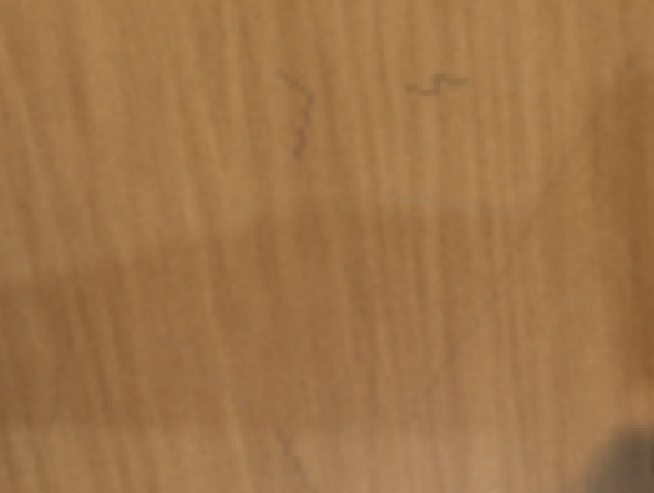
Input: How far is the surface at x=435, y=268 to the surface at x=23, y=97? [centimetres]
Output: 4.6 cm
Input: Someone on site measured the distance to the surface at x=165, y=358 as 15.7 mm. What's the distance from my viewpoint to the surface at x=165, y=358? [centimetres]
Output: About 15.7 cm, going by the photo. Is 15.7 mm a typo?
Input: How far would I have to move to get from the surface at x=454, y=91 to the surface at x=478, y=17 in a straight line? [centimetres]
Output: 0.8 cm
